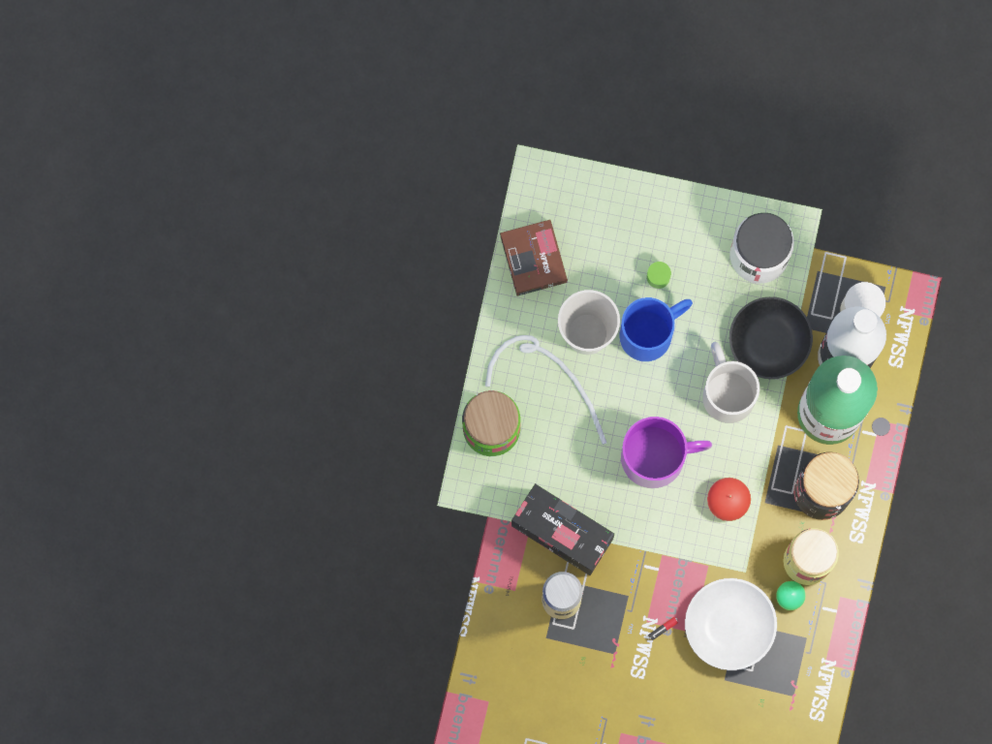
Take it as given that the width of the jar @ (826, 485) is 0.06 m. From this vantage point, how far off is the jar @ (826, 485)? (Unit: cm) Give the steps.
Real size ≈ 6.0 cm (from the question)
Opposite edges: (802, 470), (850, 502)
Size in pixels = √((850 − 802)² + (502 − 470)²) = 58 px
Focal length ≈ 3740 px
Depth = focal length × real size ÷ size in pixels = 3740 × 6.0 ÷ 58 = 386.9 cm
